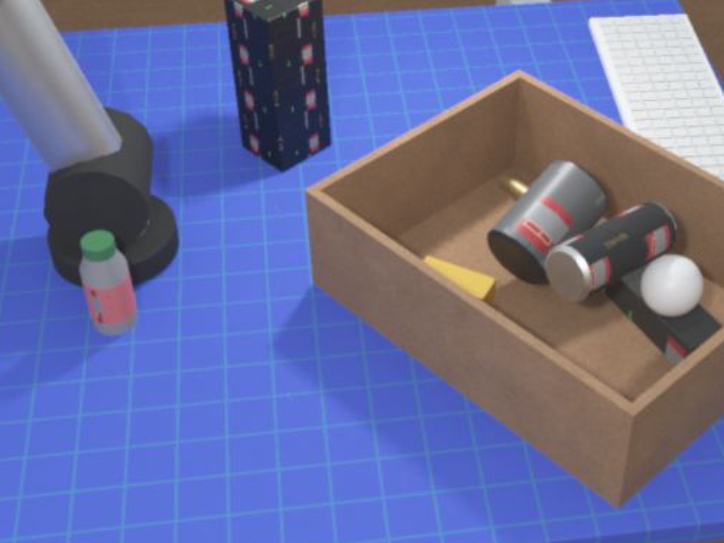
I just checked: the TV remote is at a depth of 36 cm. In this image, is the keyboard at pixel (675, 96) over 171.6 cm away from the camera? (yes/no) no
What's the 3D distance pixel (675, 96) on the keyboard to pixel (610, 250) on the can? approx. 45.2 cm
